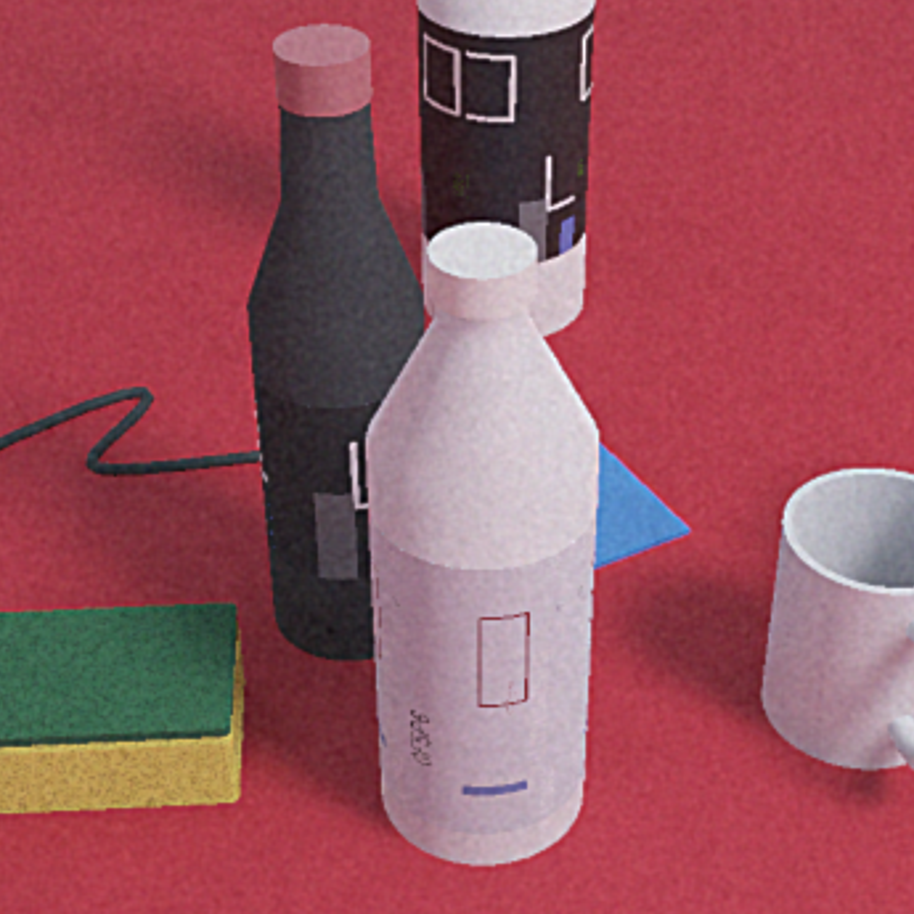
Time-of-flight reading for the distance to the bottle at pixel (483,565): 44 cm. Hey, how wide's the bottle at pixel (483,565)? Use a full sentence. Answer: The bottle at pixel (483,565) has a width of 5.4 cm.
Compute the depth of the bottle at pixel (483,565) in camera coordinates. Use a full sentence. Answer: Relative to the camera, the bottle at pixel (483,565) sits at a depth of 44 cm.
